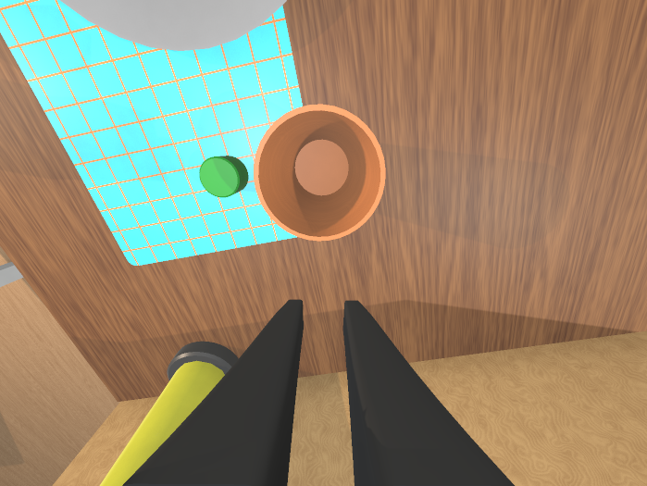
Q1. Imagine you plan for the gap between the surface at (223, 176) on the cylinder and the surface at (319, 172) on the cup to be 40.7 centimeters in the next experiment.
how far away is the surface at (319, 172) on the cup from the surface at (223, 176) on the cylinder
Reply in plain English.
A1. Straight-line distance, the surface at (223, 176) on the cylinder to the surface at (319, 172) on the cup: 8.5 centimeters.

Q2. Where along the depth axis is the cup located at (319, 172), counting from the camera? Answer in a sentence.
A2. The camera depth at the cup located at (319, 172) is 22.6 centimeters.

